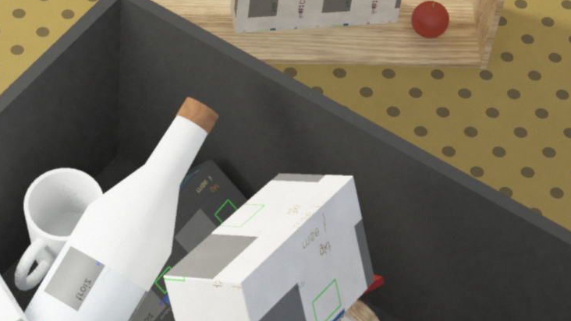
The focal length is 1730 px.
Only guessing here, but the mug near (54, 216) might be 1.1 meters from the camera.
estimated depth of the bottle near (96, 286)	1.3 meters
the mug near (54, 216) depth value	1.5 meters
